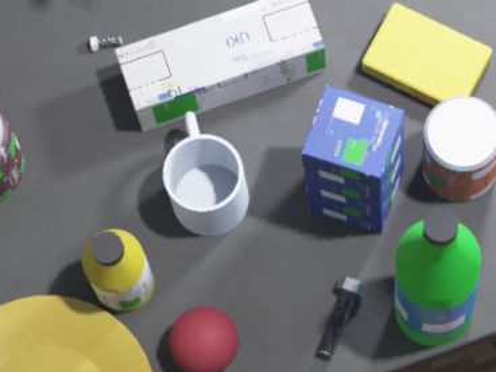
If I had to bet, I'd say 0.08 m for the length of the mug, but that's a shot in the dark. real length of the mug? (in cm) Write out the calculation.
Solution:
Depth ~ 216.5 cm
Edge pixels: (185, 119), (223, 233)
Size in the image = sqrt((223 - 185)**2 + (233 - 119)**2) = 120 px
Focal length ~ 2240 px
True size = depth * size in the image / focal length = 216.5 * 120 / 2240 = 11.6 cm
